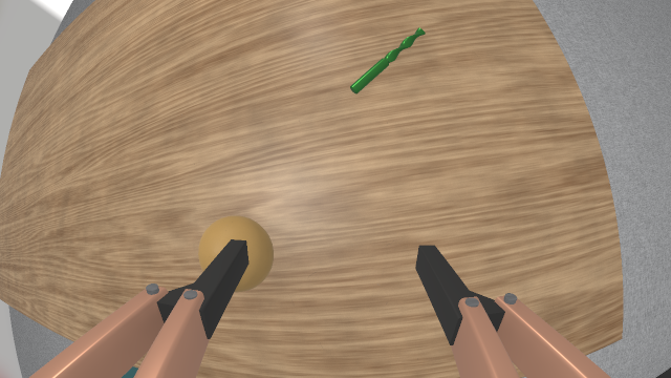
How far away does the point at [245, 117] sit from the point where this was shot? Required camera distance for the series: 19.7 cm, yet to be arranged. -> 30.3 cm
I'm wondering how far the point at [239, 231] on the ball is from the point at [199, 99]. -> 20.7 cm
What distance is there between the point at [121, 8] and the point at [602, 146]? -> 172.3 cm
